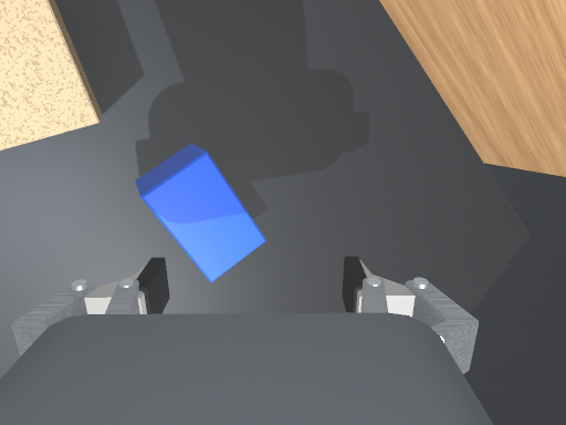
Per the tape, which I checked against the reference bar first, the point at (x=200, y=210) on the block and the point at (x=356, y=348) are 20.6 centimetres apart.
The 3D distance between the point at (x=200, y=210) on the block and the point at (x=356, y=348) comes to 20.6 centimetres.
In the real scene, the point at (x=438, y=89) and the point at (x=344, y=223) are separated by 34.9 centimetres, point to point.
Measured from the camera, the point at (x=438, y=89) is 62 centimetres away.
